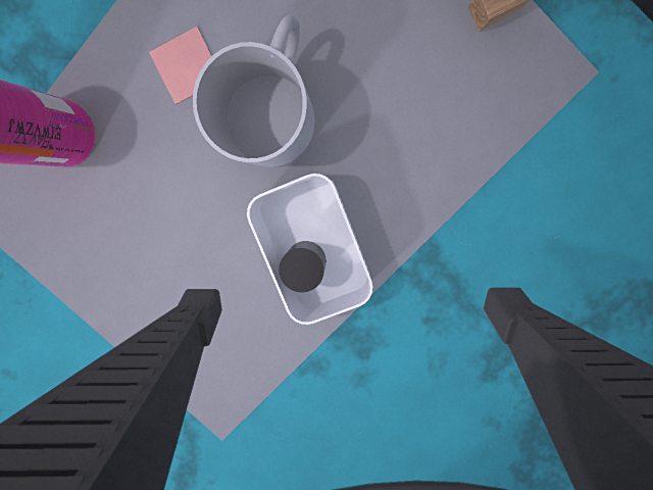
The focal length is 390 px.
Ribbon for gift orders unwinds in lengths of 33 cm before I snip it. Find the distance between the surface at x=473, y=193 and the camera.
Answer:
38 cm
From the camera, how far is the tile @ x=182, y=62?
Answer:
37 cm
